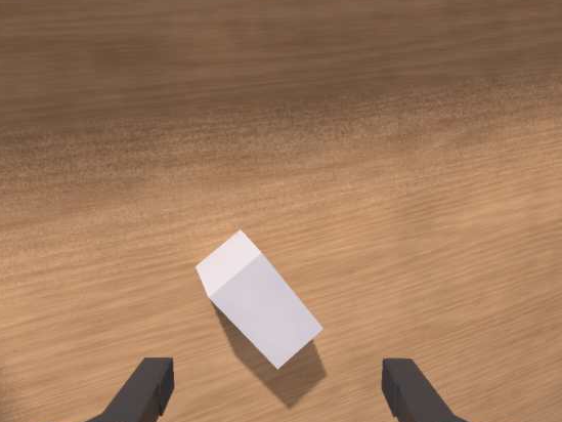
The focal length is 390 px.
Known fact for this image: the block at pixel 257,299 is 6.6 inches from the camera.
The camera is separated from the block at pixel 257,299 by 6.6 inches.
